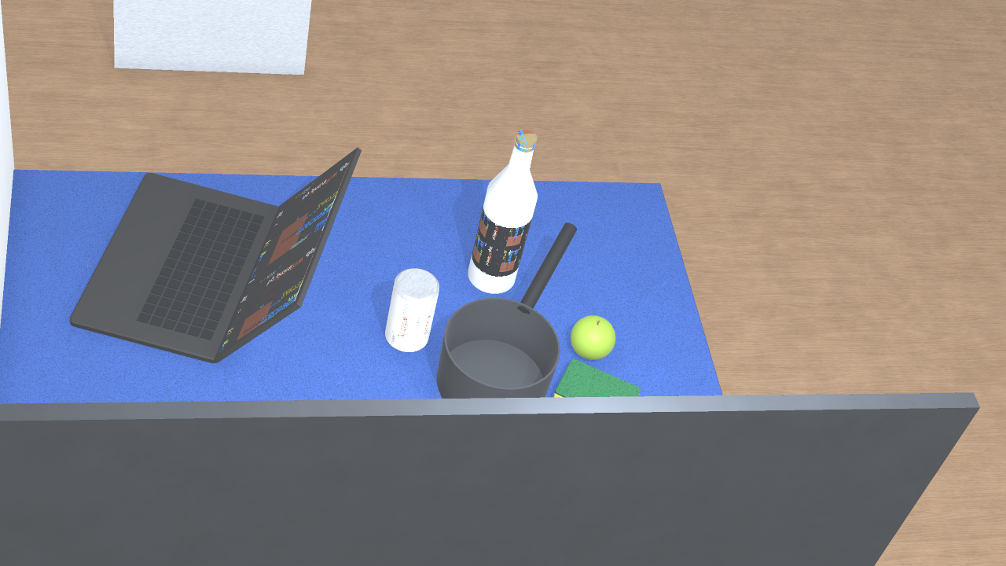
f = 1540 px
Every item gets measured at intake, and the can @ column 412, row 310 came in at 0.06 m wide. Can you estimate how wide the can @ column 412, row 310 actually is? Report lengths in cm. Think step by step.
Actual span ≈ 6.0 cm, as given
No estimate is needed, so the answer is 6.0 cm.
